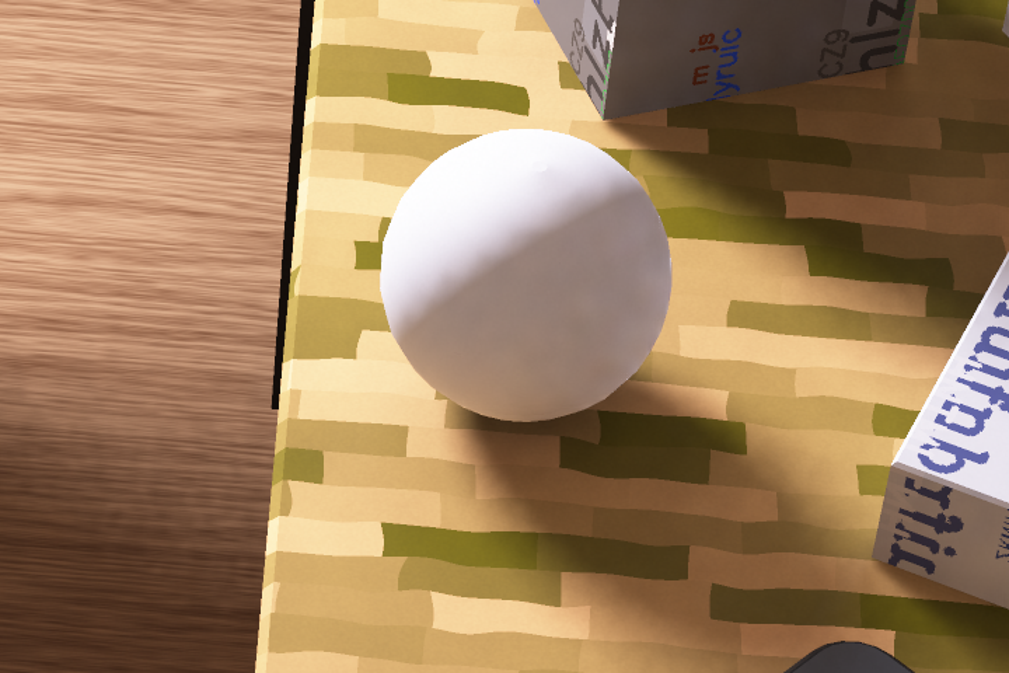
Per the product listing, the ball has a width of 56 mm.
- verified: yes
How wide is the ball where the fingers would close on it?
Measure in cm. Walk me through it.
True size ≈ 5.6 cm (from the question)
So the width is 5.6 cm.
